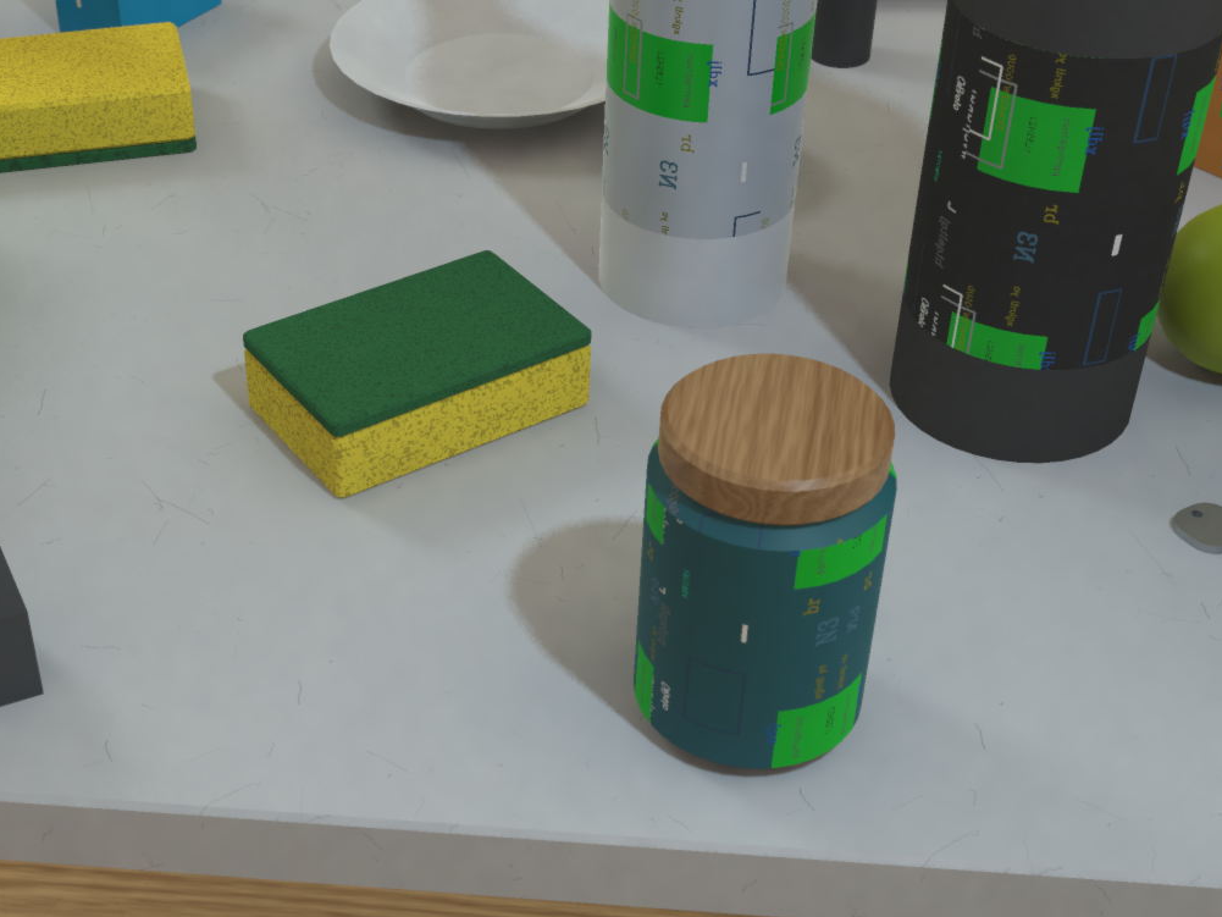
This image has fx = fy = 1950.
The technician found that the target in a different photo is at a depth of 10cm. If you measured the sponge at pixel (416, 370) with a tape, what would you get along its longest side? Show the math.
Distance from the camera ≈ 71.0 cm
Opposite edges: (267, 423), (575, 319)
Size in the image = sqrt((575 - 267)^2 + (423 - 319)^2) = 325 px
Physical size = distance from the camera * size in the image / focal length = 71.0 * 325 / 1950 = 11.8 cm
